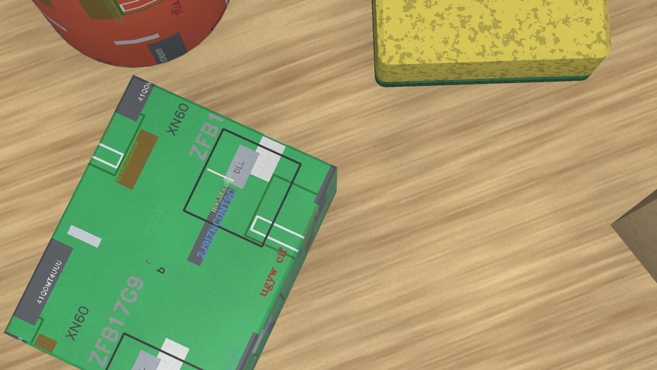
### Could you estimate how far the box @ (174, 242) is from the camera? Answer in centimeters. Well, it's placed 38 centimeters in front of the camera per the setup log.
38 centimeters

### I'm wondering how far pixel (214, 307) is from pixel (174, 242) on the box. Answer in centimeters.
2.5 centimeters

